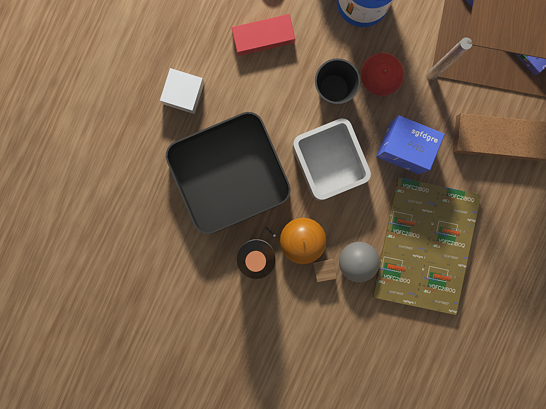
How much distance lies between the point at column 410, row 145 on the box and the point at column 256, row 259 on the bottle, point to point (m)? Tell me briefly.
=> It comes to 0.32 metres.
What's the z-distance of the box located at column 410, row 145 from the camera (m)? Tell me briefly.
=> The depth is 1.67 metres.
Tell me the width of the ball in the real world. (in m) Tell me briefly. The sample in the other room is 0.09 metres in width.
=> Looks like 0.06 metres.
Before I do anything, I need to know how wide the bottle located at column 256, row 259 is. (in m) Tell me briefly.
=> Close to 0.06 metres.
